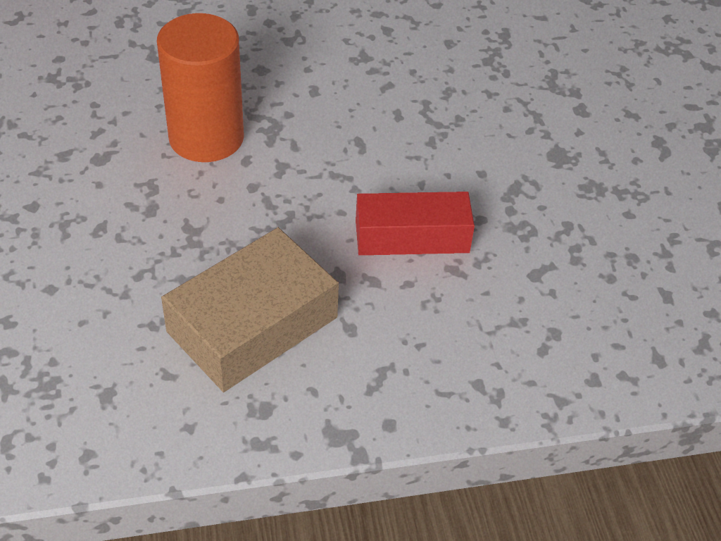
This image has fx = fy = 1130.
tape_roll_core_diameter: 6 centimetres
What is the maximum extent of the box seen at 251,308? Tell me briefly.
About 6.9 centimetres, I think.
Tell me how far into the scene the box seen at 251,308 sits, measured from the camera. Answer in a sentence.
It's roughly 47.8 centimetres from the lens.
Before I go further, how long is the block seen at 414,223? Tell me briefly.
around 5.5 centimetres
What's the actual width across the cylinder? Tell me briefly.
Around 3.7 centimetres across.
